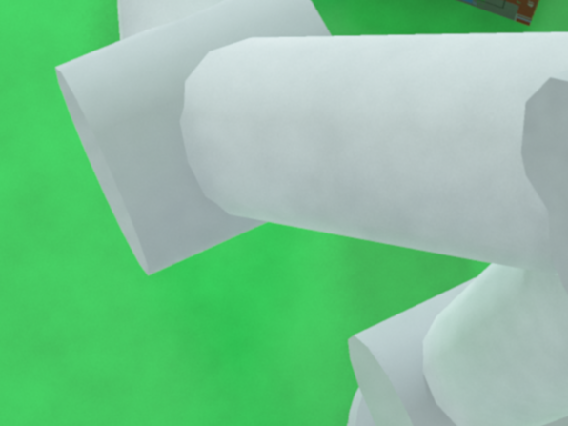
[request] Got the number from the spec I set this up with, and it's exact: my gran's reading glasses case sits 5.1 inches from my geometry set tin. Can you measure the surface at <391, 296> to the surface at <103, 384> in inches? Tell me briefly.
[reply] 6.7 inches or so.
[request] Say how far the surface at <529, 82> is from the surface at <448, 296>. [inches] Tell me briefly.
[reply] Just about 10.9 inches.
